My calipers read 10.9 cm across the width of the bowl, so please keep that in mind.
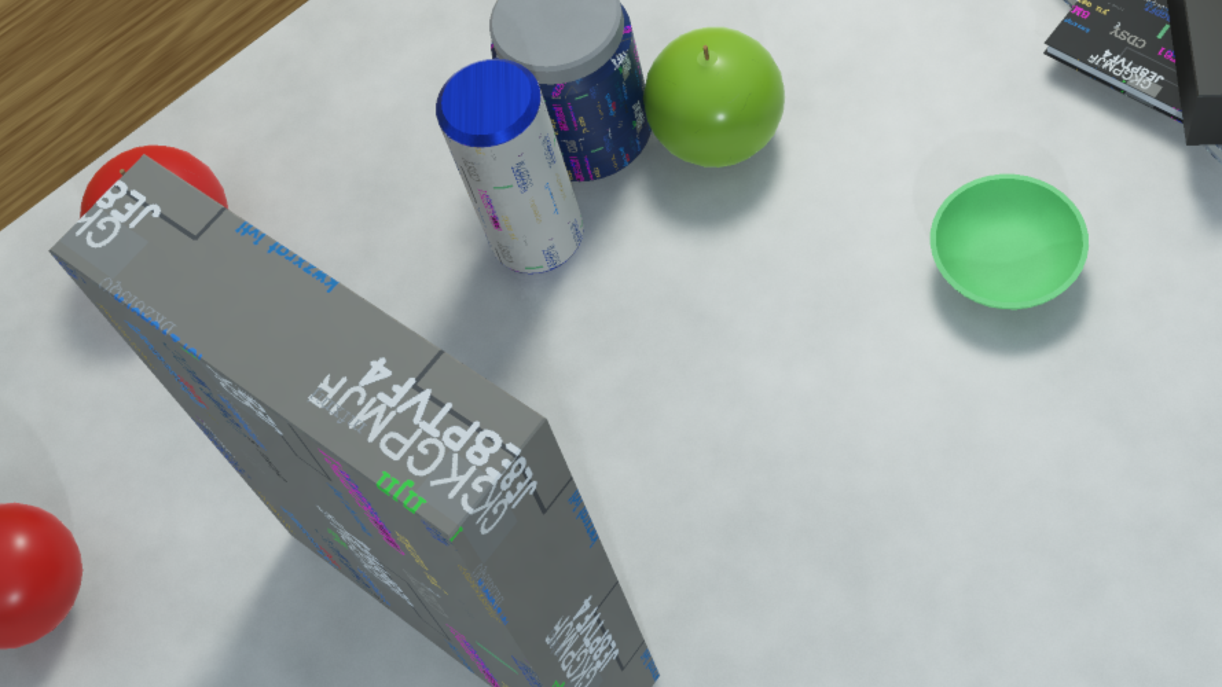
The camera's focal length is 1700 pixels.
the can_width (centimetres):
7
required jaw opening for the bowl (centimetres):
10.9
